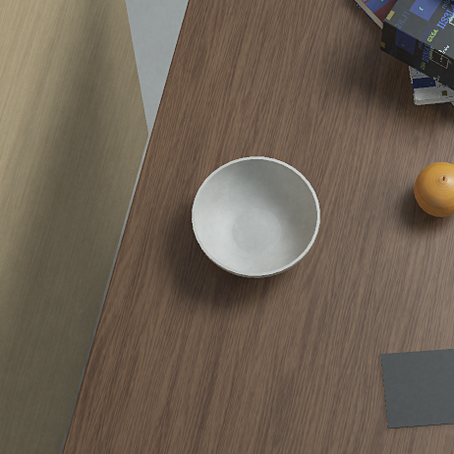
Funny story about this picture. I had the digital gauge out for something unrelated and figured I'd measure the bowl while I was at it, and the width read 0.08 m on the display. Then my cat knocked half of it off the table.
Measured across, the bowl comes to 0.08 m.
